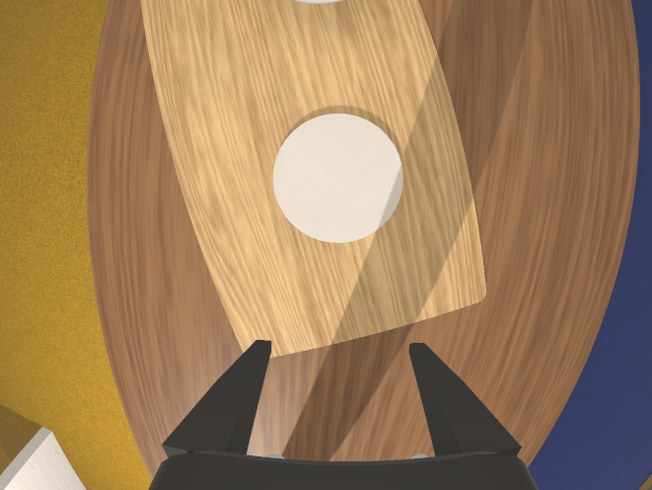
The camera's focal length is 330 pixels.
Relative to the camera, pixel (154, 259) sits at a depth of 27.3 centimeters.
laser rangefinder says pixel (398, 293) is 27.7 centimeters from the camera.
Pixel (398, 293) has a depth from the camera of 27.7 centimeters.
